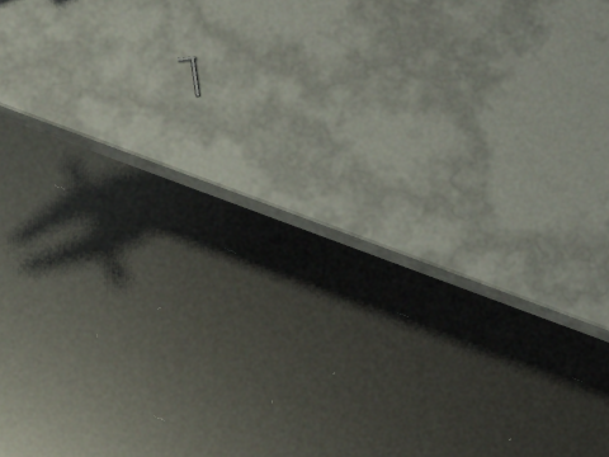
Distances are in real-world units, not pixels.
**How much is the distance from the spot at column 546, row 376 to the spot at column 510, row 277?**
2.1 ft

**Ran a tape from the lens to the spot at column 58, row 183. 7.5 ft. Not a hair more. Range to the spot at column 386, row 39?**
5.5 ft

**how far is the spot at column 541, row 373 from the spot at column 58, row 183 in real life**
1.9 ft

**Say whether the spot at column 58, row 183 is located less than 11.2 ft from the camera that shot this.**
Yes

